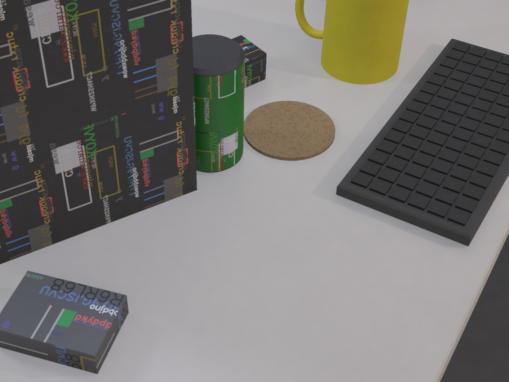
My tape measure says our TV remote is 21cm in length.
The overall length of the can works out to 13.1cm.
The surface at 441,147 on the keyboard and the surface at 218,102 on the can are 23.1cm apart.
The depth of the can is 76.5cm.
